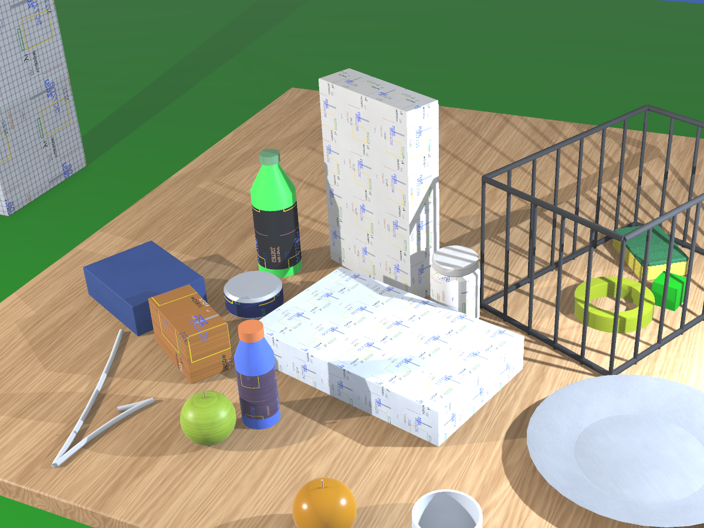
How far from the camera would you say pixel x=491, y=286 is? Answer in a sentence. That's 5 ft.
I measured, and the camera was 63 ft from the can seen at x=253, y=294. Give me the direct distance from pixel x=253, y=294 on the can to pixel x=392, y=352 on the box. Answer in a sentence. It comes to 0.9 ft.
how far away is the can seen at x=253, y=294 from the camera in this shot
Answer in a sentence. 63 ft can't be right. It looks like about 4.8 ft.
